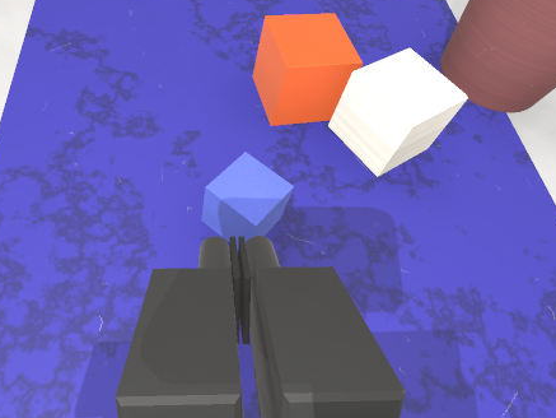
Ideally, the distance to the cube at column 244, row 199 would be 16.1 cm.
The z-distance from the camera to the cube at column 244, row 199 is 15.1 cm.
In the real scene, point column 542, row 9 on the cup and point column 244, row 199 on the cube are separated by 15.8 cm, point to point.
